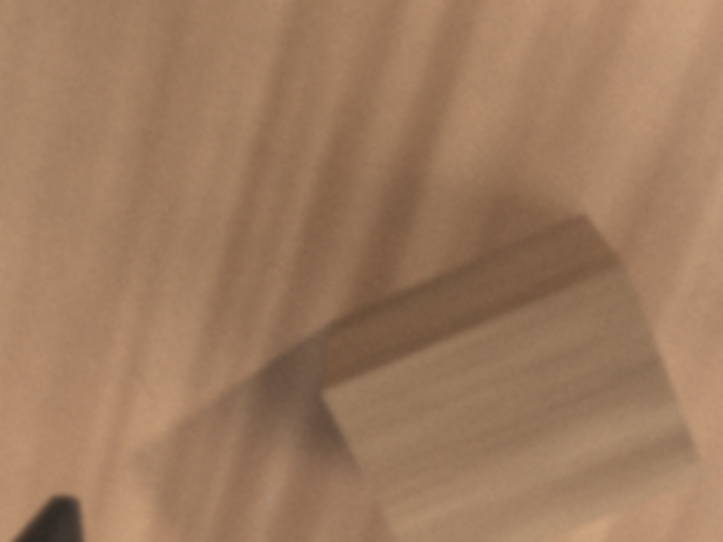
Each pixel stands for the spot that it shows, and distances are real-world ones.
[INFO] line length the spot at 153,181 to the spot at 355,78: 0.025 meters
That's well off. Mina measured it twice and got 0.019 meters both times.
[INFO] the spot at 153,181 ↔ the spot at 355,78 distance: 0.019 meters
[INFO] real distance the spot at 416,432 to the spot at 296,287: 0.019 meters
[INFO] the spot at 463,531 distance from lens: 0.076 meters
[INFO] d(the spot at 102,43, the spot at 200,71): 0.008 meters
